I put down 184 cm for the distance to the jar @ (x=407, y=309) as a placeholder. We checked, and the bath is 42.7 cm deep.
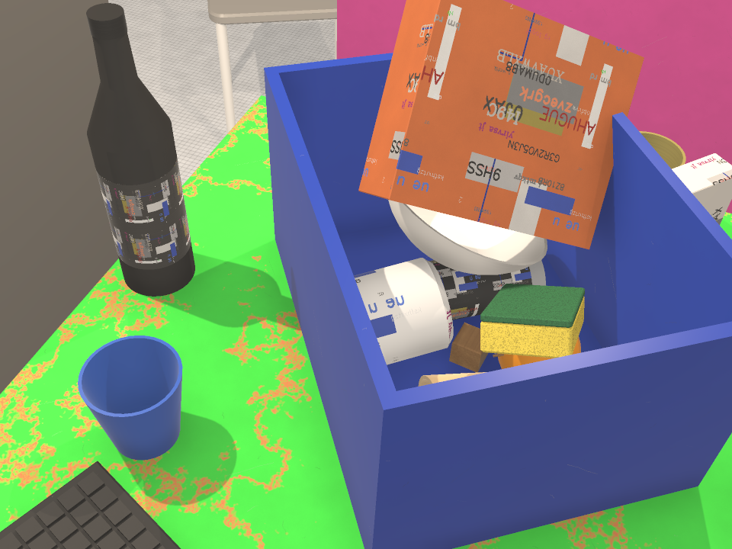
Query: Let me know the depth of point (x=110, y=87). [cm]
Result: 69.8 cm.
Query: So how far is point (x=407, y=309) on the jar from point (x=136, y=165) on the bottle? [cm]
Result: 27.6 cm.
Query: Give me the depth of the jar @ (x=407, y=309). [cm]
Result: 70 cm.
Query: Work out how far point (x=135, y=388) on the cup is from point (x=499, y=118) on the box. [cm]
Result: 40.1 cm.
